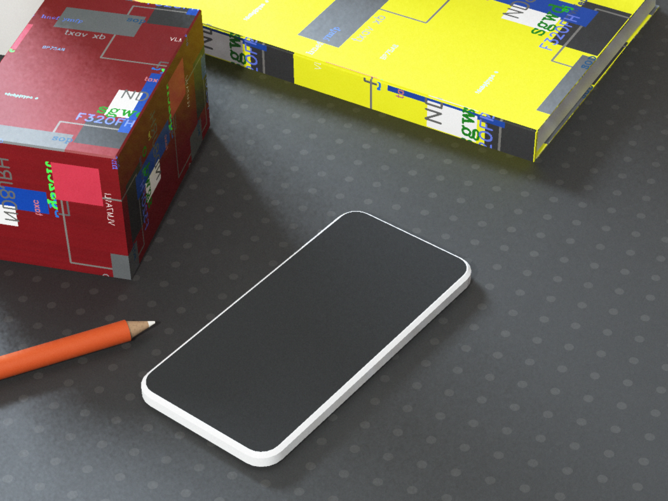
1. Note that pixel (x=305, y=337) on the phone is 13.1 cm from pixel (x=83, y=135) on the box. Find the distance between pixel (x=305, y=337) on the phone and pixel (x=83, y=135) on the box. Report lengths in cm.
13.1 cm.
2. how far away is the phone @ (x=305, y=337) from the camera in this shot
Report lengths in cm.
70.3 cm.
